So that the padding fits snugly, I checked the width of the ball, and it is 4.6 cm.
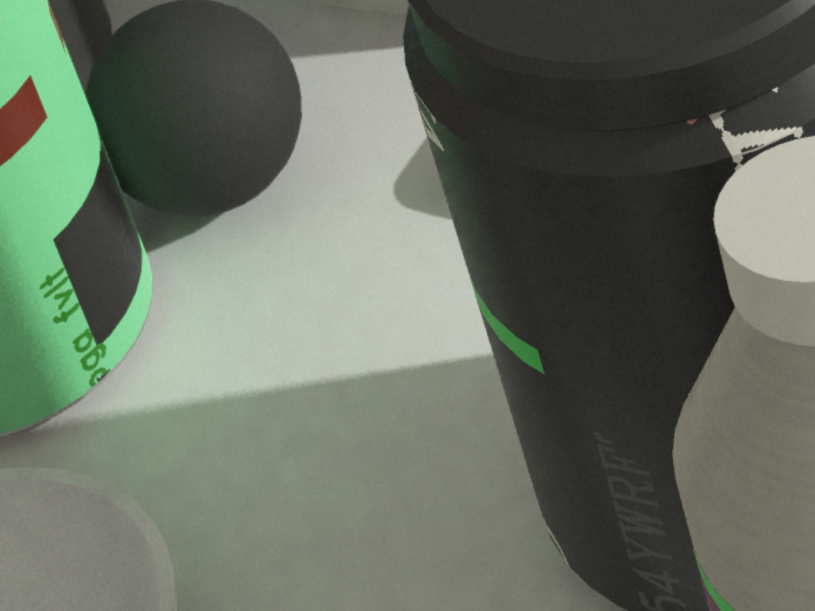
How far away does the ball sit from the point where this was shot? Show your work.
Real span ≈ 4.6 cm (given)
Endpoints: (103, 143), (294, 68)
Apparent span = √((294 - 103)² + (143 - 68)²) = 205 px
Focal length ≈ 3200 px
Distance from the camera = focal length · real span / apparent span = 3200 · 4.6 / 205 = 71.8 cm
